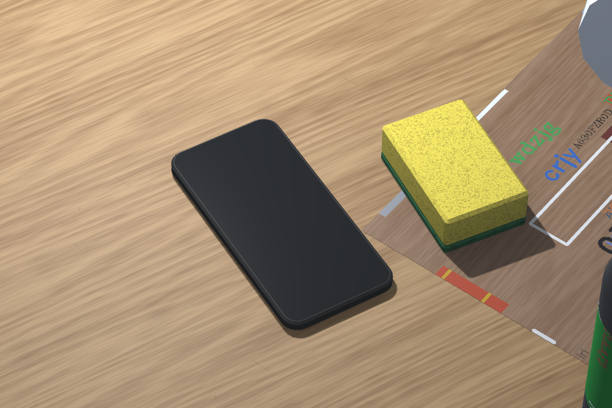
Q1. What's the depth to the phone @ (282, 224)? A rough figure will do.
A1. About 153 centimetres

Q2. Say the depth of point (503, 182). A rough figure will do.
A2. About 152 centimetres

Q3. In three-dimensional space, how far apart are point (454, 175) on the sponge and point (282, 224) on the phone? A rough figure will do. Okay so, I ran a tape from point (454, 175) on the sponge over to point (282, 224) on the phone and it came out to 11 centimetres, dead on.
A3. 11 centimetres

